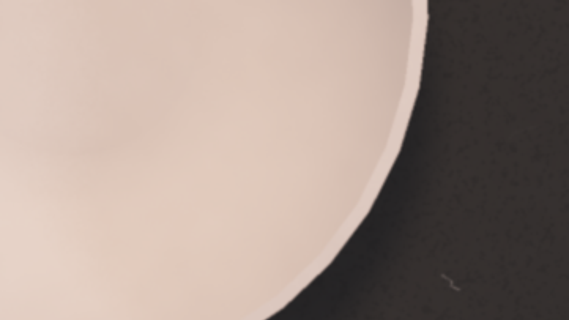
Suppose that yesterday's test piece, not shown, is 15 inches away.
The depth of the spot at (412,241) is 8.8 inches.
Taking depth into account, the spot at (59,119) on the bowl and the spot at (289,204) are 2.5 inches apart.
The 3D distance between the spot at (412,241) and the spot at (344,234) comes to 1.8 inches.
